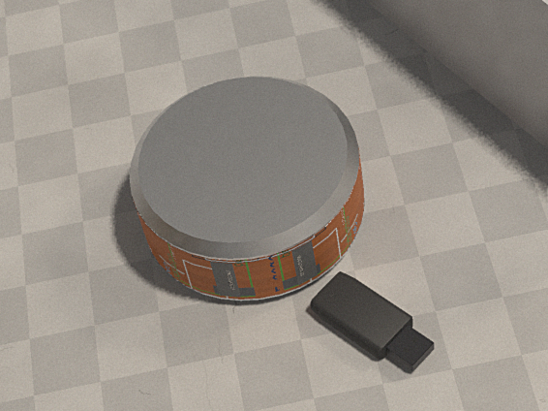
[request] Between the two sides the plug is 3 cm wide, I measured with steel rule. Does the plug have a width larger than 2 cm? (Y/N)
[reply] Y.
